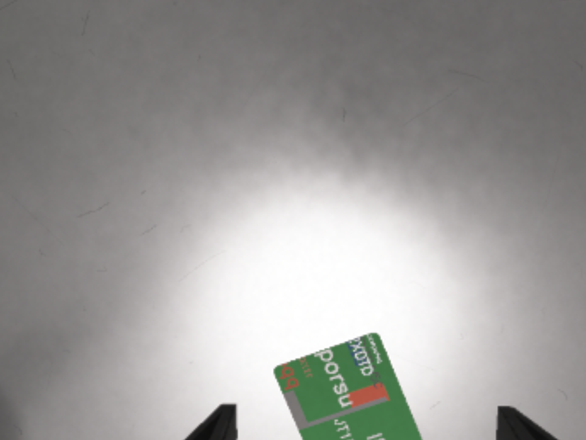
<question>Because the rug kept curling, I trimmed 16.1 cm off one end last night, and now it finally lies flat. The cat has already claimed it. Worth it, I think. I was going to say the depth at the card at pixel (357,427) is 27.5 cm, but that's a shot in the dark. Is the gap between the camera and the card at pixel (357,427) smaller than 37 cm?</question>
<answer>Yes</answer>
